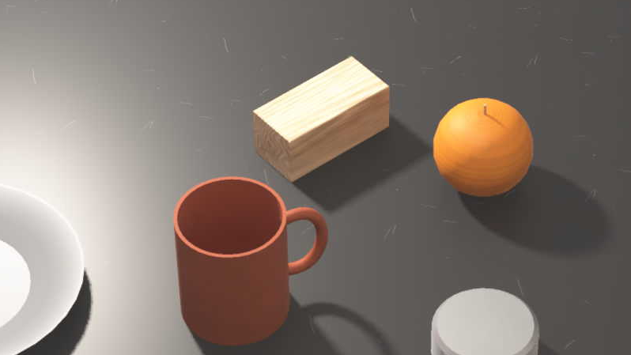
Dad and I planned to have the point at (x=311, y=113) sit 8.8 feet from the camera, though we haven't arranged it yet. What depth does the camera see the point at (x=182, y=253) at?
about 6.4 feet

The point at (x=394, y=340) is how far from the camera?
about 6.5 feet

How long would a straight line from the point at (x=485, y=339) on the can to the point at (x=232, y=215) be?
about 0.8 feet

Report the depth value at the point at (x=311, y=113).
about 6.9 feet

